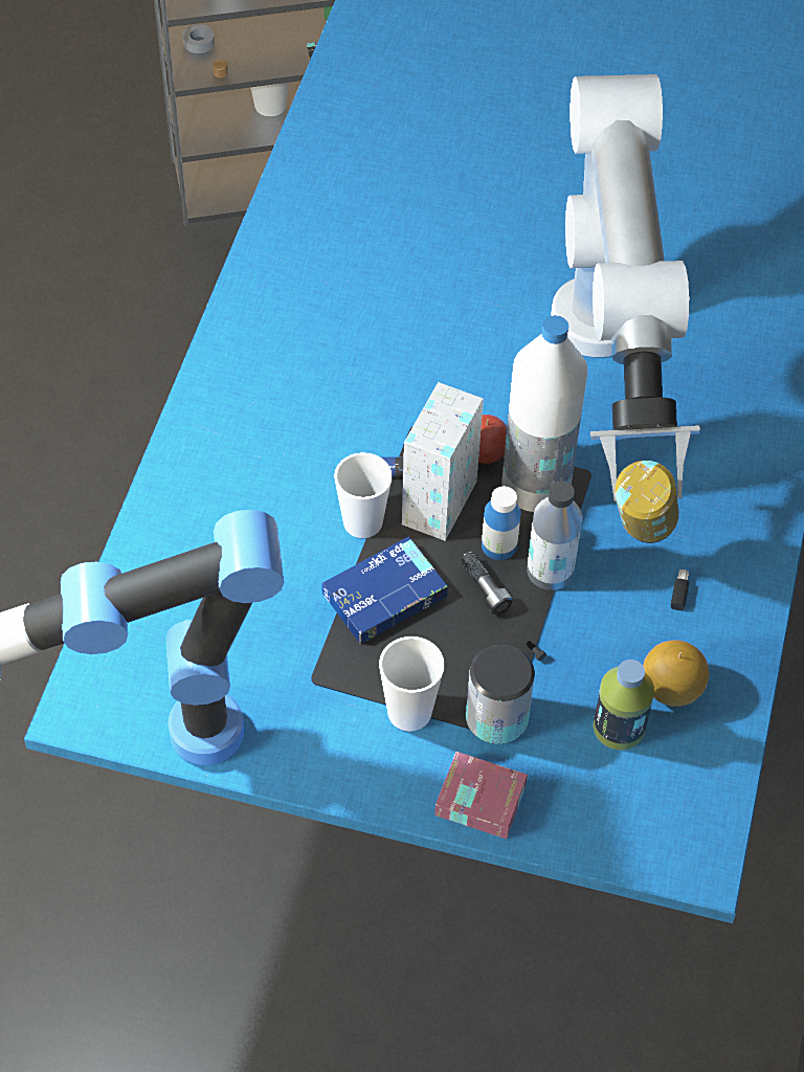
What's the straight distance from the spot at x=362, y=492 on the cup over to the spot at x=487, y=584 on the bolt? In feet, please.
~0.7 feet
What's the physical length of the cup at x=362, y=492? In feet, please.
~0.4 feet
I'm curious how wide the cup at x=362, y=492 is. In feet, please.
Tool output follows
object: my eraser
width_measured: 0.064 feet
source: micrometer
~0.2 feet
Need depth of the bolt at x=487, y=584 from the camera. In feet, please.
~8 feet
